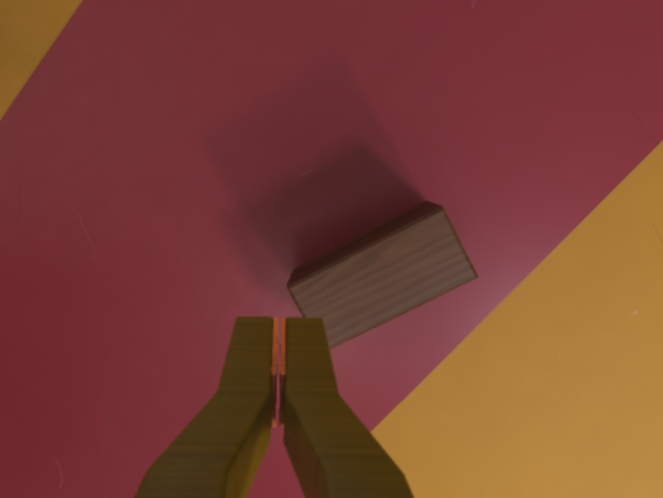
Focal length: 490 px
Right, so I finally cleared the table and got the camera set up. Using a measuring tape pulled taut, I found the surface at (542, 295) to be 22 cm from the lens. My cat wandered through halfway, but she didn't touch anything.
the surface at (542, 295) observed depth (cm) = 22
